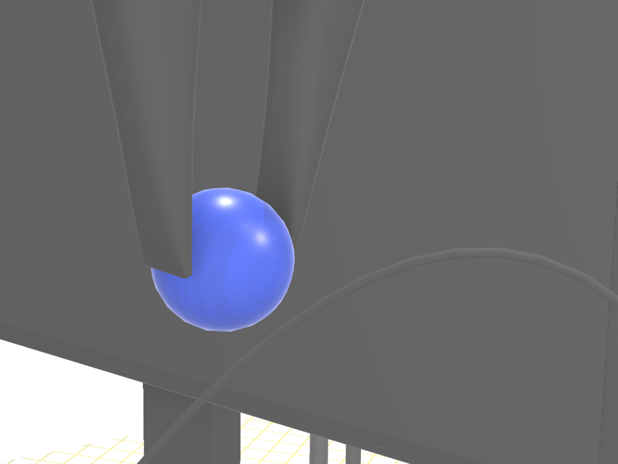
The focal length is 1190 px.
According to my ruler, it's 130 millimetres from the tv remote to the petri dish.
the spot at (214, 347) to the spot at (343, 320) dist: 92 millimetres
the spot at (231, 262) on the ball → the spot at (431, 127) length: 250 millimetres
